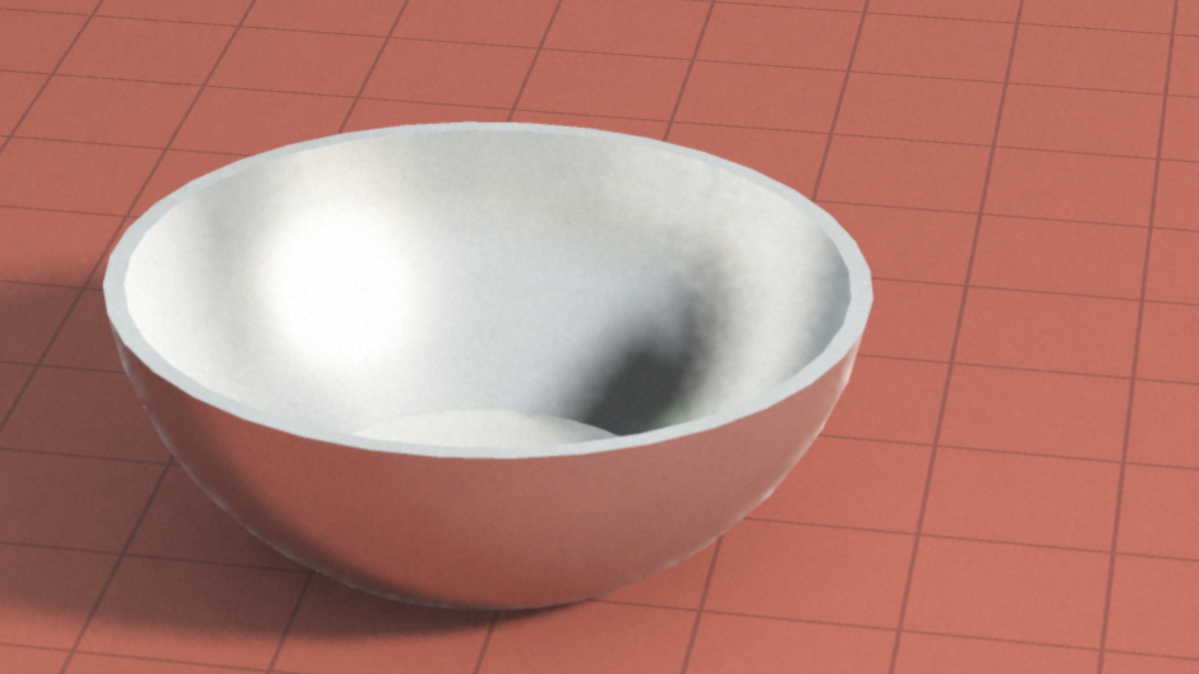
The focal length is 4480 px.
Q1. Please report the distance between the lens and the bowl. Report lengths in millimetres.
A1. 678 mm

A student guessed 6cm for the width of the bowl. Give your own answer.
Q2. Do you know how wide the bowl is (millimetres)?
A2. 100 mm

